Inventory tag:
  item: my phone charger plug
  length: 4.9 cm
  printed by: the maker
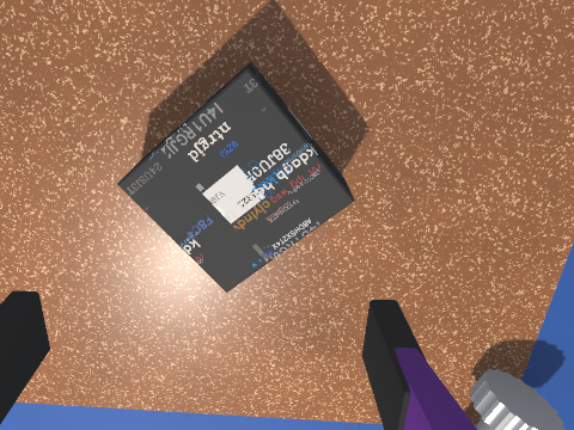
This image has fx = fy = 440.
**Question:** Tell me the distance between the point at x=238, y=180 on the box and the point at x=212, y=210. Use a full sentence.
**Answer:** The segment joining the point at x=238, y=180 on the box and the point at x=212, y=210 has a length of 1.5 cm.

